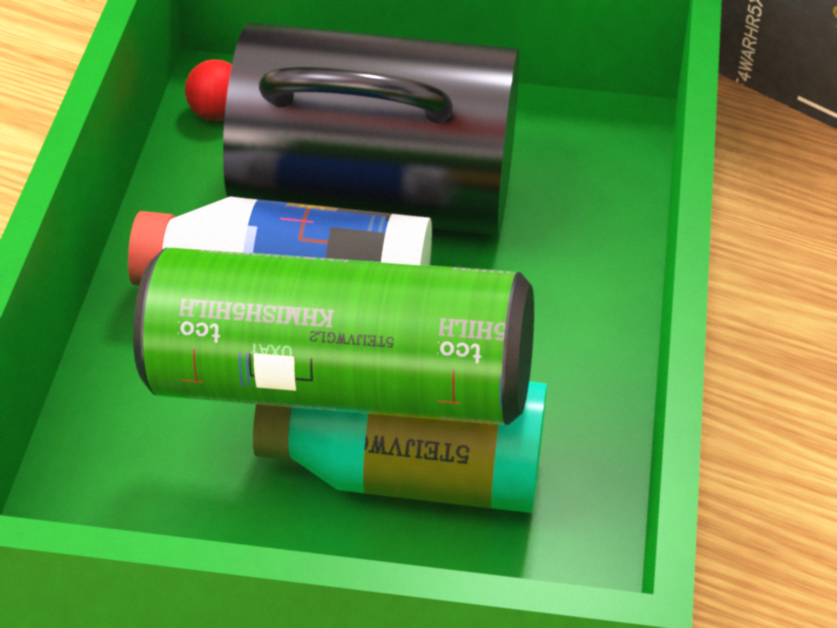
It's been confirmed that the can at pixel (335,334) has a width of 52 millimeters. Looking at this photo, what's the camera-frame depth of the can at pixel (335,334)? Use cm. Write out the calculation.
Actual size ≈ 5.2 cm, as given
Edges: (327, 410), (338, 259)
Apparent size = √((338 - 327)² + (410 - 259)²) = 151 px
Focal length ≈ 1980 px
Depth = focal length × actual size / apparent size = 1980 × 5.2 / 151 = 68.2 cm
